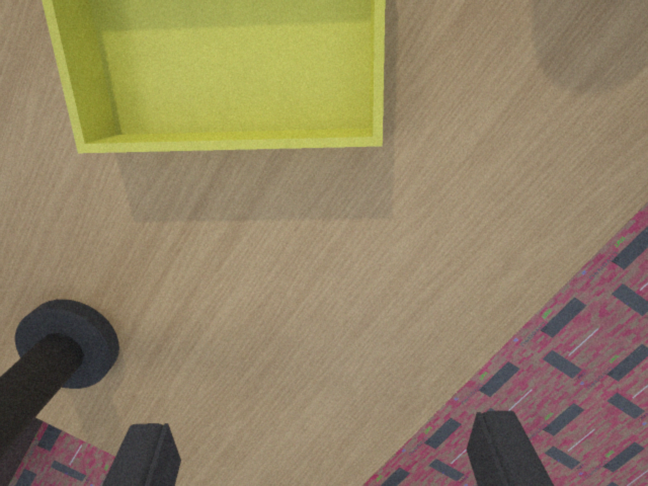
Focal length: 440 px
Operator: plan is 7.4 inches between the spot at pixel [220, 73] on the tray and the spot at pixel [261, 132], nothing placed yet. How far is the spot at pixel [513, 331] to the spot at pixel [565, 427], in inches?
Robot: They're about 45.6 inches apart.
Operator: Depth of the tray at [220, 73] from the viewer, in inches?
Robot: It's about 12.8 inches away.
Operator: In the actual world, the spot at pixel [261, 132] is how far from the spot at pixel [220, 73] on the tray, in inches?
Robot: Just about 2 inches.
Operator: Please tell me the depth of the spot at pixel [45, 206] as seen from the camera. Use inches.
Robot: Somewhere near 14.8 inches.
